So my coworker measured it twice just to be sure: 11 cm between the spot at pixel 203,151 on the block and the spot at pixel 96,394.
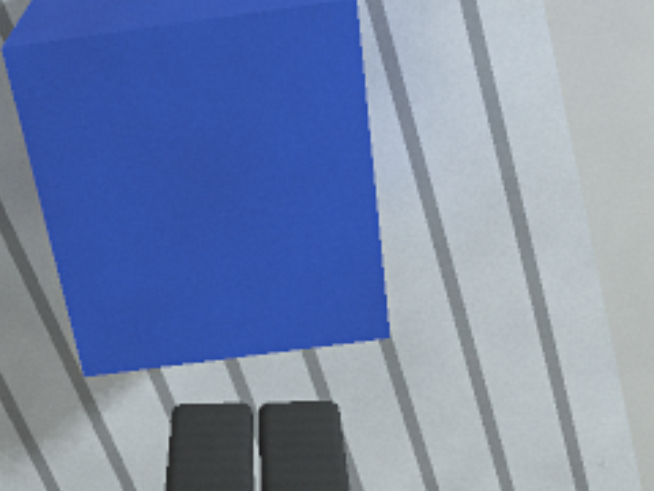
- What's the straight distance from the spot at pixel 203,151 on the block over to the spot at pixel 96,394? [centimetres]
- 11 cm
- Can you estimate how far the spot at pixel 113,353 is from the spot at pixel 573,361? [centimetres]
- 13 cm
